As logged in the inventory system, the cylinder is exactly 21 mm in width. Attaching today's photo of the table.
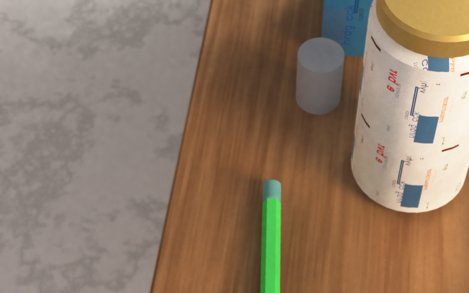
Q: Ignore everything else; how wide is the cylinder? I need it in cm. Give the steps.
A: Real span = 2.1 cm (as stated)
So the width is 2.1 cm.
